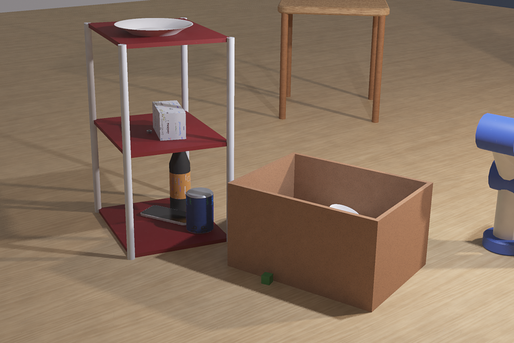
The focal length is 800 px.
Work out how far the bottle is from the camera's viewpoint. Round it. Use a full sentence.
The bottle sits 226 centimetres from the camera.
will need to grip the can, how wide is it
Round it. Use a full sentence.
The can has a width of 7 centimetres.
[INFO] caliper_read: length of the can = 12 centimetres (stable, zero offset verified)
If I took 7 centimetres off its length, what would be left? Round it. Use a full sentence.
It works out to 5 centimetres.
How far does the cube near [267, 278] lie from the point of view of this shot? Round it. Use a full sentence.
The range from the camera to the cube near [267, 278] is 183 centimetres.
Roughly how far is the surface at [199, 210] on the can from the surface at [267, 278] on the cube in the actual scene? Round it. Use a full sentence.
A straight line from the surface at [199, 210] on the can to the surface at [267, 278] on the cube would be 31 centimetres long.
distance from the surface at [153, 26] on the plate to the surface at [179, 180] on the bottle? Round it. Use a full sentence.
The 3D distance between the surface at [153, 26] on the plate and the surface at [179, 180] on the bottle comes to 44 centimetres.
